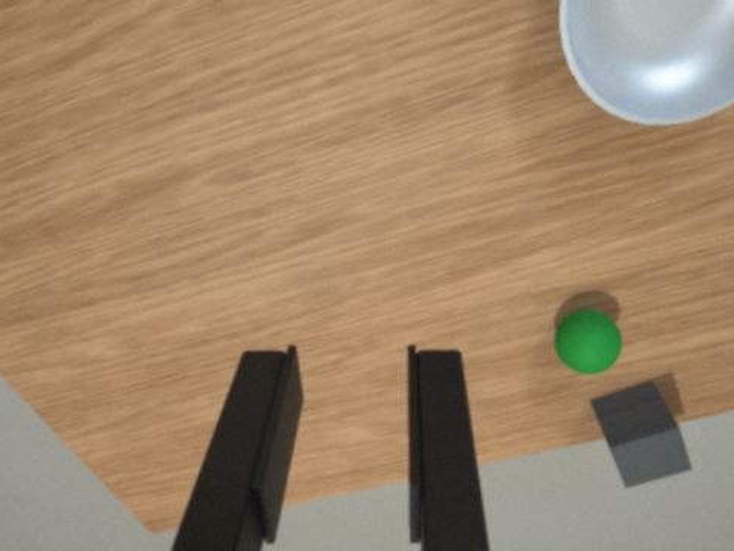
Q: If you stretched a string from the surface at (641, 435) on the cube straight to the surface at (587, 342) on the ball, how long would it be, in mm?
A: about 92mm
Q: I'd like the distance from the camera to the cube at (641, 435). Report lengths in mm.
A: about 370mm
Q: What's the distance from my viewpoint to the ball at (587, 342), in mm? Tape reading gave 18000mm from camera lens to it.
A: About 337mm, going by the photo. Is 18000mm a typo?
